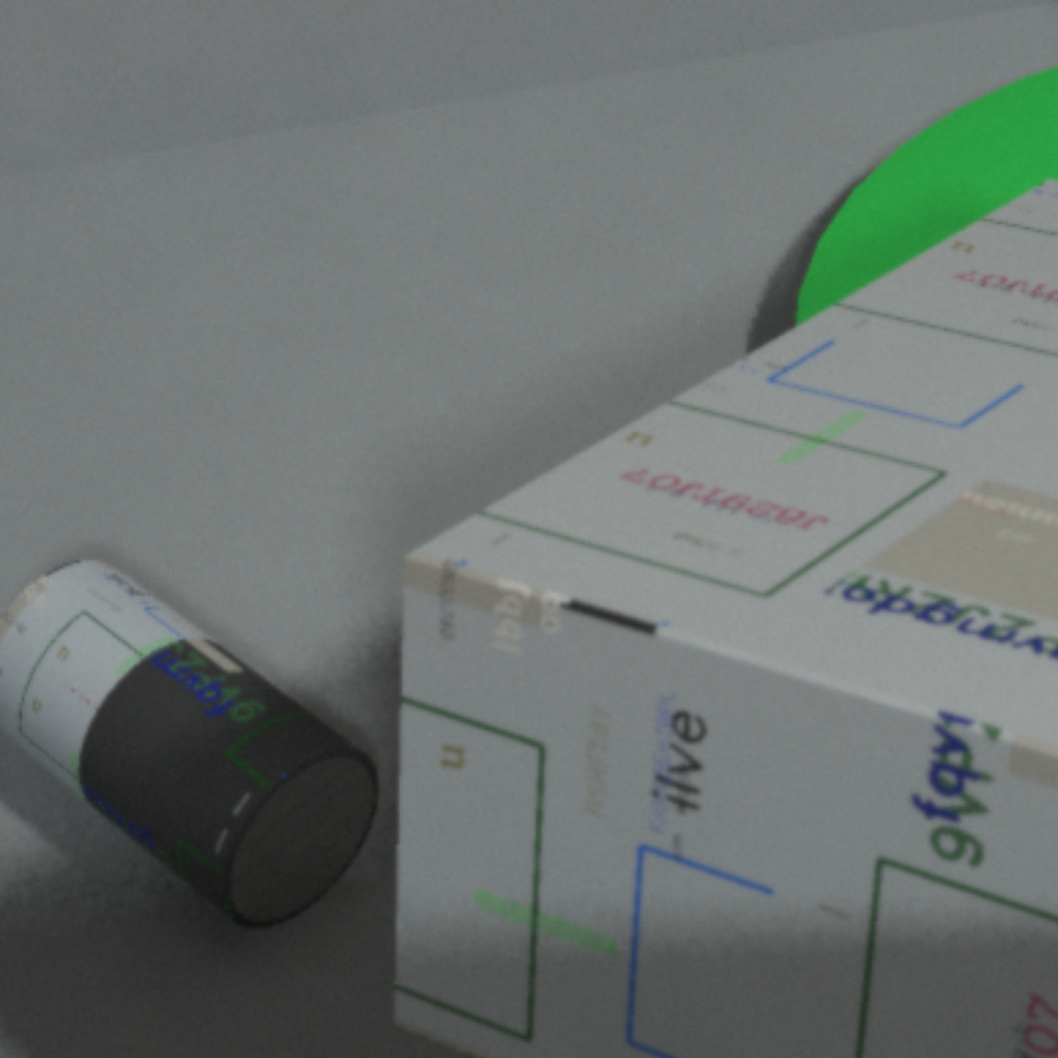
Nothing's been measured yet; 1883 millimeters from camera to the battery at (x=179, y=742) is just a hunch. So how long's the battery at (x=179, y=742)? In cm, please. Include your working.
Depth ≈ 51.5 cm
Endpoints: (3, 614), (344, 870)
Apparent size = √((344 - 3)² + (870 - 614)²) = 426 px
Focal length ≈ 3240 px
Actual size = depth × apparent size / focal length = 51.5 × 426 / 3240 = 6.8 cm
